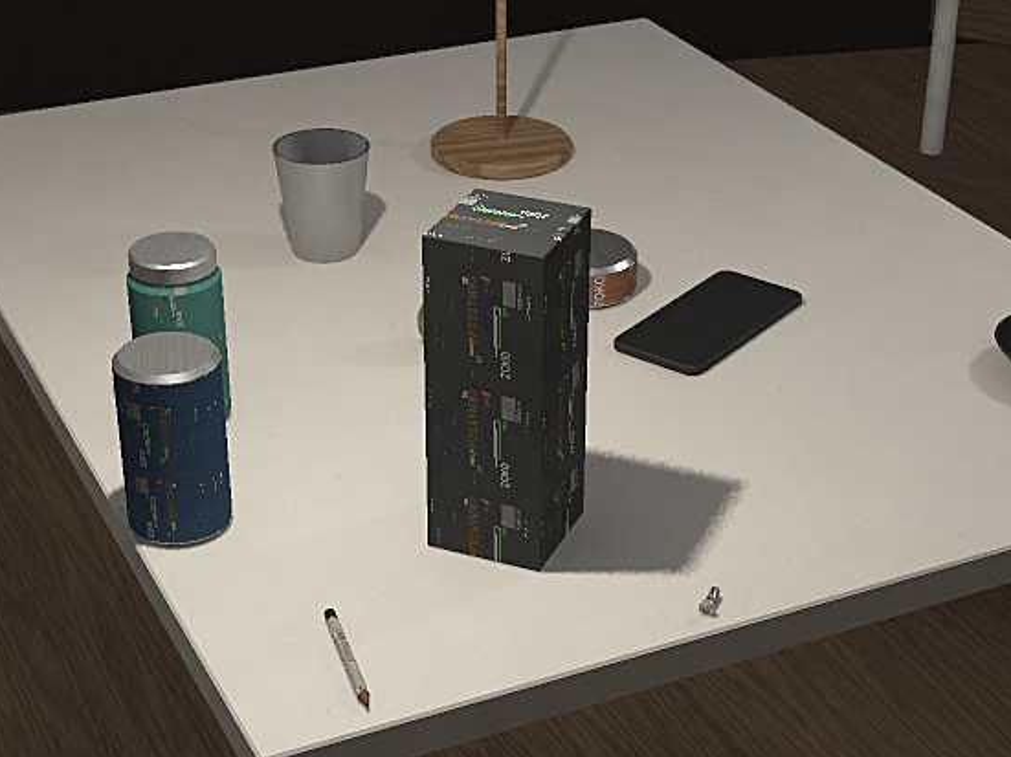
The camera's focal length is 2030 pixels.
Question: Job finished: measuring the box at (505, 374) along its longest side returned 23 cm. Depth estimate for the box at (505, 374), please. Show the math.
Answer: True size ≈ 23.0 cm (given)
Edge pixels: (506, 195), (506, 563)
Size in pixels = 563 - 195 = 368 px
Depth = focal length · true size / size in pixels = 2030 · 23.0 / 368 = 126.9 cm
